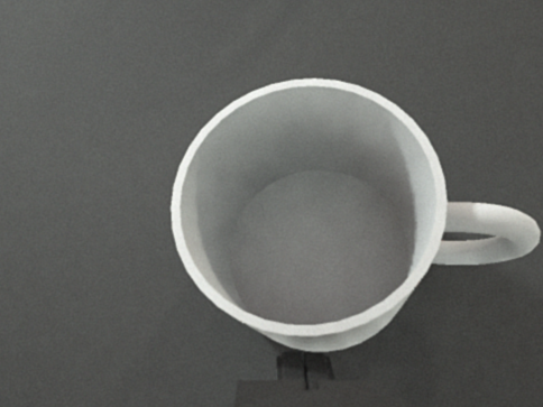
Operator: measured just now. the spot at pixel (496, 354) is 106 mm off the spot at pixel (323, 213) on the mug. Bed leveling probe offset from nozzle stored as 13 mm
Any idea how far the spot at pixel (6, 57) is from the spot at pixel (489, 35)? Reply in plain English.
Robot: I get 331 mm.
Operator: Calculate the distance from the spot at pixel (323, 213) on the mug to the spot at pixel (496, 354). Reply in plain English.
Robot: I get 106 mm.
